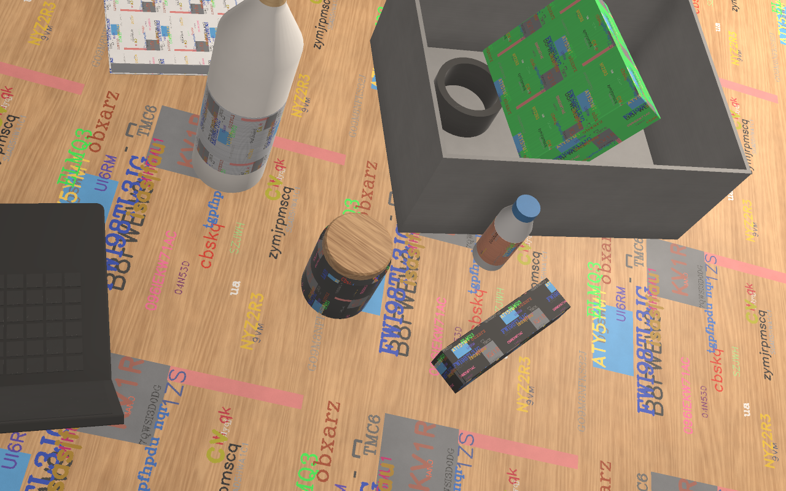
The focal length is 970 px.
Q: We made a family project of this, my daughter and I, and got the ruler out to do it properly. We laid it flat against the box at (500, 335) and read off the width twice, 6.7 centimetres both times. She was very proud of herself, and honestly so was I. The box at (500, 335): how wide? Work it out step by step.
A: True span ≈ 6.7 cm (given)
So the width is 6.7 cm.
